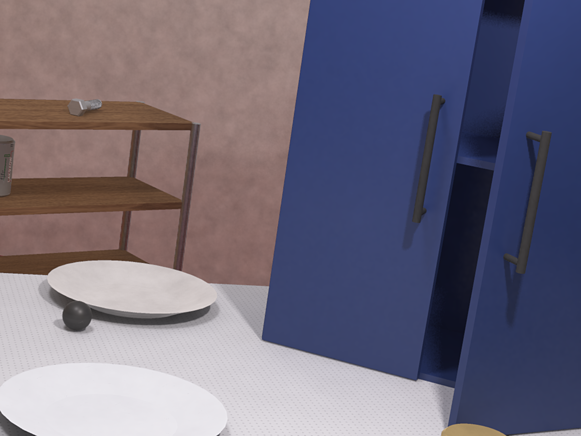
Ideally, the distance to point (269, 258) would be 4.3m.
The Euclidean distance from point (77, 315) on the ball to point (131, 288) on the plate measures 0.2m.
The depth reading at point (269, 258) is 4.4m.
